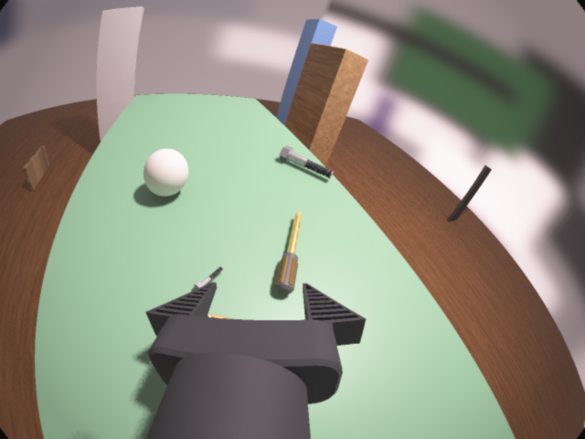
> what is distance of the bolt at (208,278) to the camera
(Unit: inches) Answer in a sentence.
The camera sees the bolt at (208,278) at a depth of 8in.
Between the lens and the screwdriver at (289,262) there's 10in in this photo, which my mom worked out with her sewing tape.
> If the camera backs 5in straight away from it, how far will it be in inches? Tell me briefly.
Going by the figure you gave, it's 15in.
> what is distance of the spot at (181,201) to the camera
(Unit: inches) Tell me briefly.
The scene depth at the spot at (181,201) is 12in.
